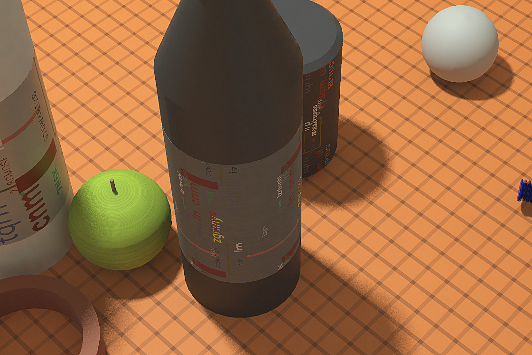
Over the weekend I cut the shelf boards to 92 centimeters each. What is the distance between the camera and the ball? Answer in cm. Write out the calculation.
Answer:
Real size ≈ 5.6 cm
Opposite edges: (432, 71), (487, 16)
Size in the image = sqrt((487 - 432)^2 + (71 - 16)^2) = 78 px
Focal length ≈ 1000 px
Distance from the camera = focal length * real size / size in the image = 1000 * 5.6 / 78 = 71.8 cm
